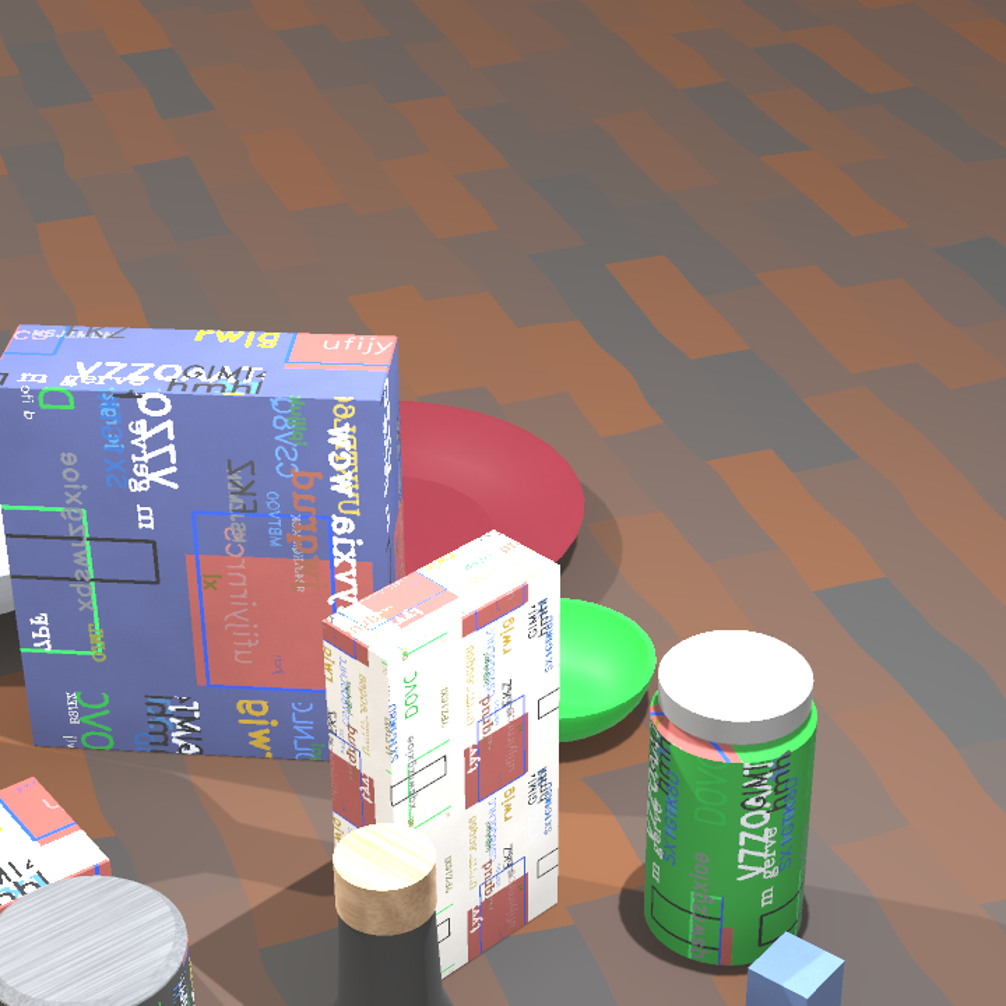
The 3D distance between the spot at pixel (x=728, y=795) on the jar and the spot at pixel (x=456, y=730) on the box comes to 0.11m.
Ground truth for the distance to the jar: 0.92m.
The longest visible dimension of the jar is 0.138m.
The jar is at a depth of 0.92m.
